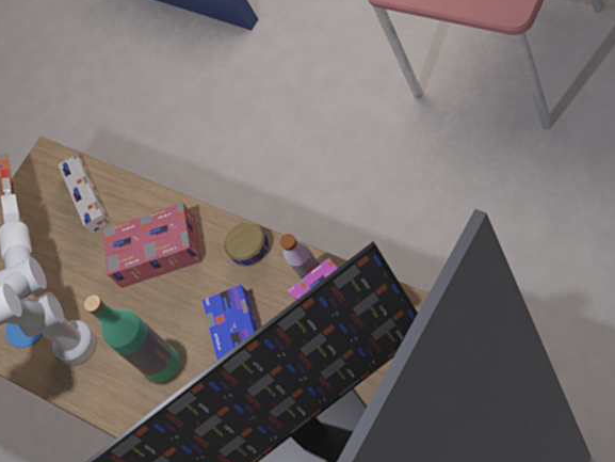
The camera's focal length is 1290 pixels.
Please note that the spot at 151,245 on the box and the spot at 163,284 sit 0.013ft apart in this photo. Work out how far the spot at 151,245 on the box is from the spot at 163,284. That 0.013ft doesn't fit this picture. I'd estimate 0.3ft.
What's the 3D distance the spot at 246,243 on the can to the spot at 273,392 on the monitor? I'd say 1.7ft.
